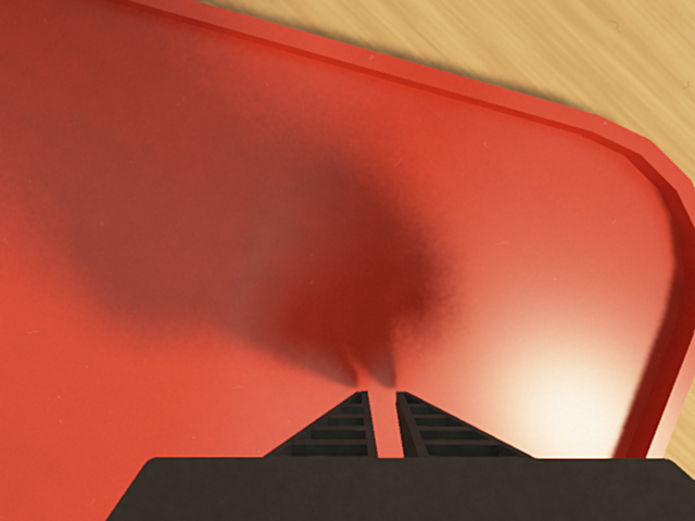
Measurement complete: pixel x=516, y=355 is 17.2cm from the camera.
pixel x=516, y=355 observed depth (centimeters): 17.2
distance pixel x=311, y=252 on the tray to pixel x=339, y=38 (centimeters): 6.4
